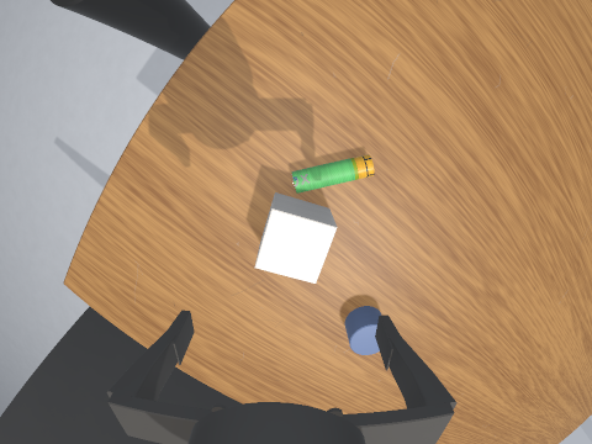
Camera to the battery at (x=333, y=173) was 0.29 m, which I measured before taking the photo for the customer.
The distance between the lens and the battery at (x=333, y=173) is 0.29 m.
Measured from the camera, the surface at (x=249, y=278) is 0.35 m away.
